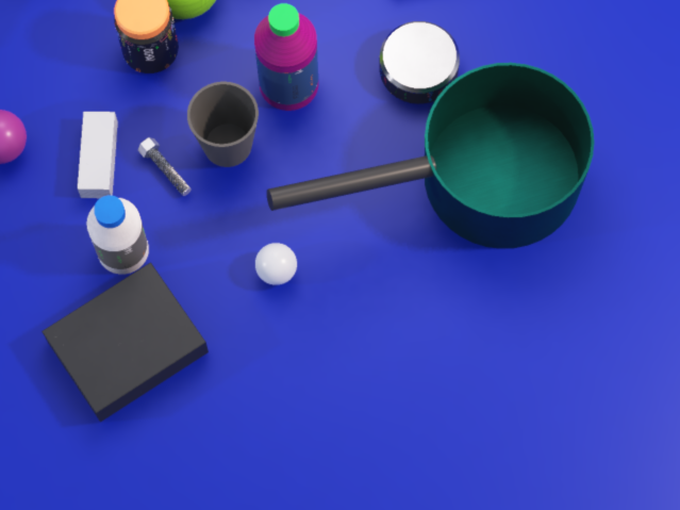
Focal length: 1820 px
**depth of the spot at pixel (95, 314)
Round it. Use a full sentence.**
The spot at pixel (95, 314) sits 1.8 m from the camera.

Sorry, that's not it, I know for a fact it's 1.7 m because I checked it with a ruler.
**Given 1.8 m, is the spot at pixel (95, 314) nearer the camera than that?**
yes

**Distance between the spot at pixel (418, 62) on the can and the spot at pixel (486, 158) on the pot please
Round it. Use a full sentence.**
From the spot at pixel (418, 62) on the can to the spot at pixel (486, 158) on the pot it is 0.1 m.

